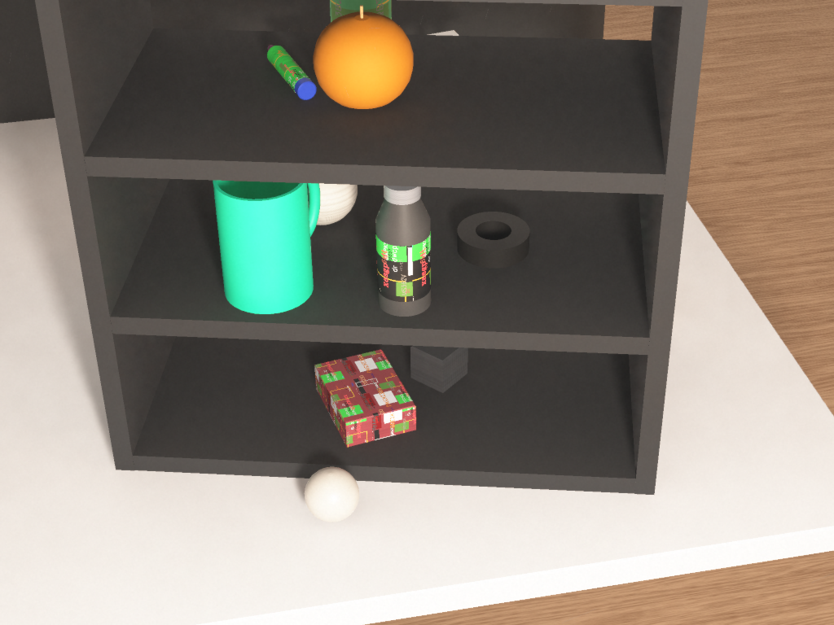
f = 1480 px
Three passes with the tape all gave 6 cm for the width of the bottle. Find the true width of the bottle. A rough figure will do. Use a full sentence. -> The width of the bottle is 6 cm.
